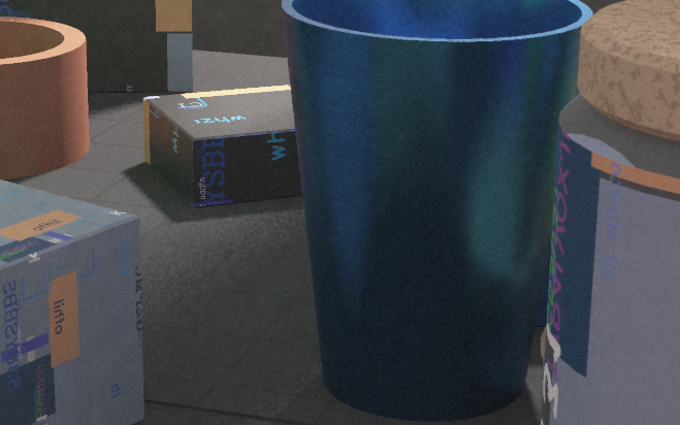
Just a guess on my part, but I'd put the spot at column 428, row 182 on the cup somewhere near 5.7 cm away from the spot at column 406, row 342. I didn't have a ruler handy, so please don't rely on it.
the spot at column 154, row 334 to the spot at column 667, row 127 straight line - 27.9 cm
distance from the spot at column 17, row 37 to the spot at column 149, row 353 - 27.1 cm
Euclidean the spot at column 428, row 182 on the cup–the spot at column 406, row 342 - 5 cm
